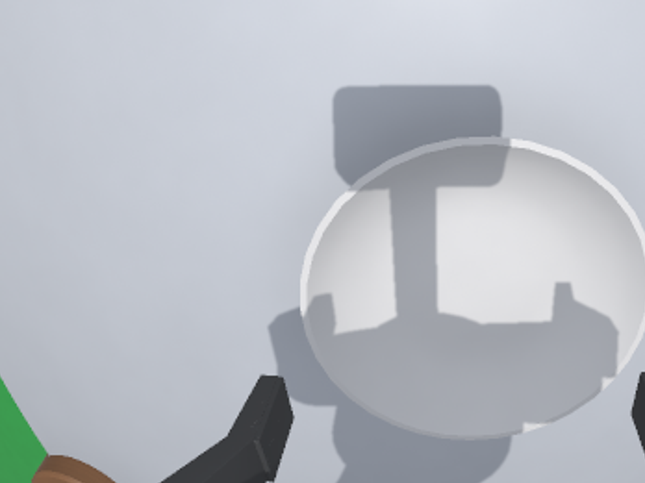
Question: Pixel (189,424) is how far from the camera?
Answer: About 31.8 cm.

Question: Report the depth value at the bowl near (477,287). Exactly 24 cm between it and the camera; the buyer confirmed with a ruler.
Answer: 24 cm.

